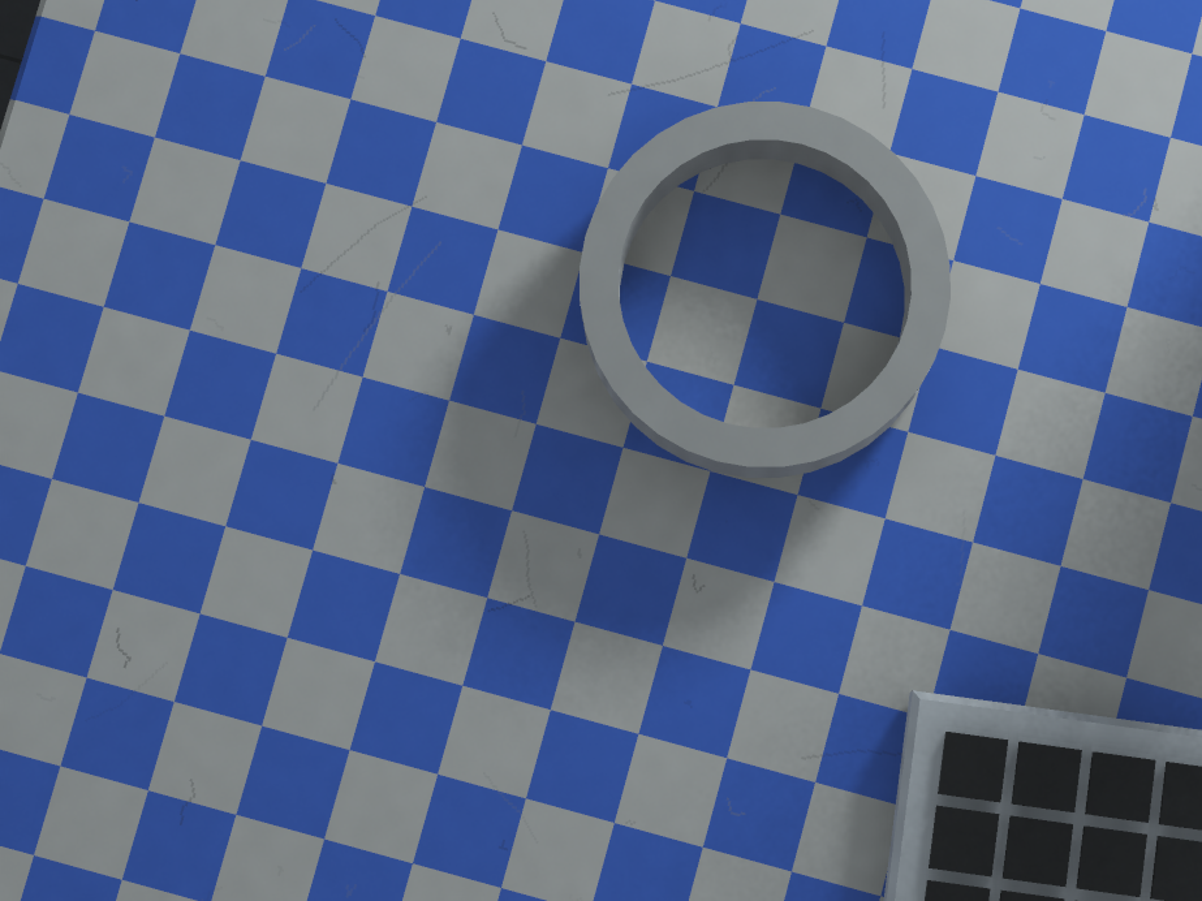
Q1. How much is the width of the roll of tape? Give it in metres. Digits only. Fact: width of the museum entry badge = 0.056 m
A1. 0.096

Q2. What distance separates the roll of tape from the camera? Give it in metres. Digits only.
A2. 0.849

